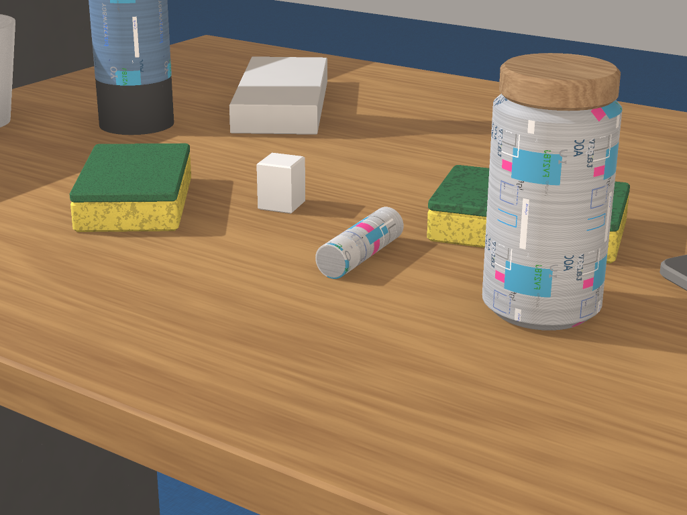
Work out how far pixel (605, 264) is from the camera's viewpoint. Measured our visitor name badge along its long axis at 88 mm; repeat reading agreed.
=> 600 mm
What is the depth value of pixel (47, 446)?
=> 1369 mm
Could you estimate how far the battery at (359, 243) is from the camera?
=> 663 mm
